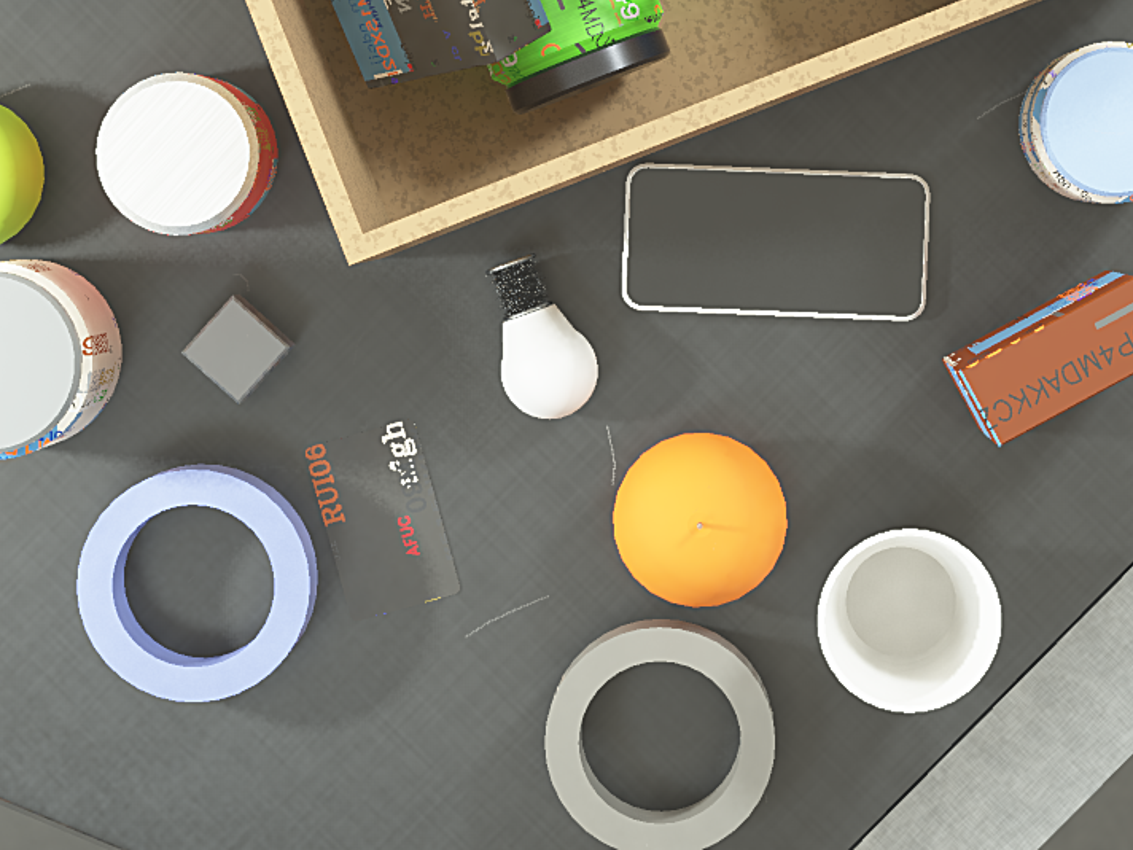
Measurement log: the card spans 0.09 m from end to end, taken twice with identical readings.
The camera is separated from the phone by 2.58 m.
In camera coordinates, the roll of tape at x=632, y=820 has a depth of 2.54 m.
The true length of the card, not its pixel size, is 0.09 m.
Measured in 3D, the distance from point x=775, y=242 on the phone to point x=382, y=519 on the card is 0.24 m.
